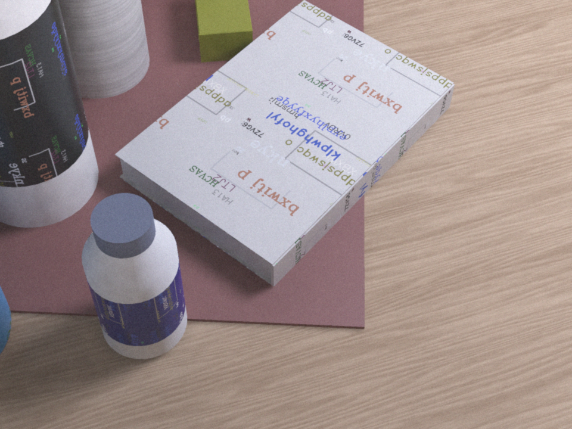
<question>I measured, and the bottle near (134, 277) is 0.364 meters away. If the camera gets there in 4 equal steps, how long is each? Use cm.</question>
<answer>9.1</answer>
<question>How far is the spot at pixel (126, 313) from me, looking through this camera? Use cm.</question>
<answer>37.8</answer>
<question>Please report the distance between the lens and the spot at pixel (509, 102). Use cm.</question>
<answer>50.7</answer>
